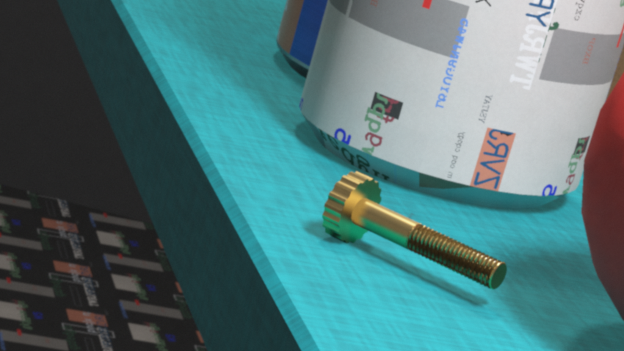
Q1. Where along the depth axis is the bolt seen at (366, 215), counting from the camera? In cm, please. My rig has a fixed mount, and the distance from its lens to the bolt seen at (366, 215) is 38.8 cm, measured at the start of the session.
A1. 38.8 cm

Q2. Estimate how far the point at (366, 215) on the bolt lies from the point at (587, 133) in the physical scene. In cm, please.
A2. 9 cm

